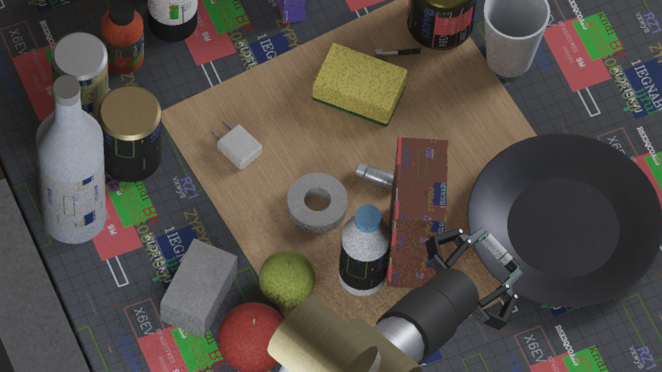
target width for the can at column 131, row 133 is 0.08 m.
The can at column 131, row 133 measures 0.07 m across.
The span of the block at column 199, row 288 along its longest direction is 0.1 m.
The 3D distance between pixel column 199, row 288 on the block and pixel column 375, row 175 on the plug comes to 0.27 m.
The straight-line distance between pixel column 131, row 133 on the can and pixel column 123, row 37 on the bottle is 0.15 m.
